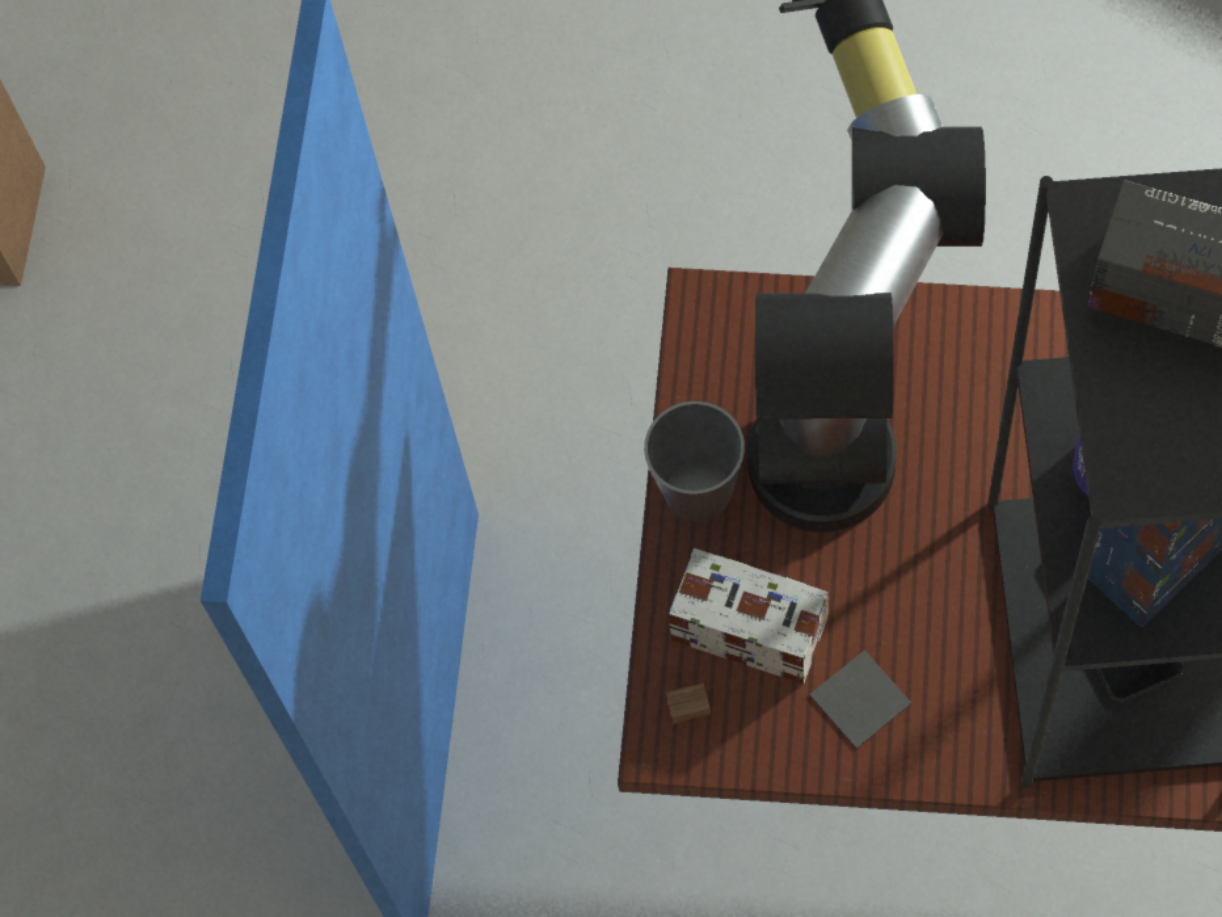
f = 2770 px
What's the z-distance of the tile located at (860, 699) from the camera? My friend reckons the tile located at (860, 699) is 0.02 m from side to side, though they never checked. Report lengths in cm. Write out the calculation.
True size ≈ 6.1 cm
Endpoints: (834, 720), (887, 677)
Size in pixels = sqrt((887 - 834)^2 + (720 - 677)^2) = 68 px
Depth = focal length * true size / size in pixels = 2770 * 6.1 / 68 = 248.5 cm
